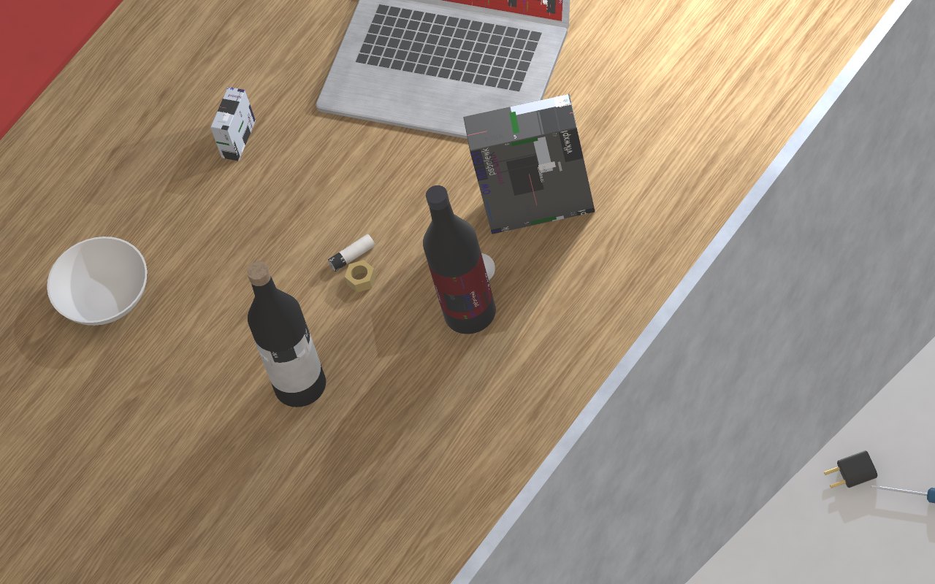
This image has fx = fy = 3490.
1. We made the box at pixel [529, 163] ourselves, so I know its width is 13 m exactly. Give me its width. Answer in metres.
It looks closer to 0.15 m, so I'd double-check that 13 m.
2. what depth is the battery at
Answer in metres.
I'd estimate 5.09 m.
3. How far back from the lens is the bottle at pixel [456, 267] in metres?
It's 4.86 m away.
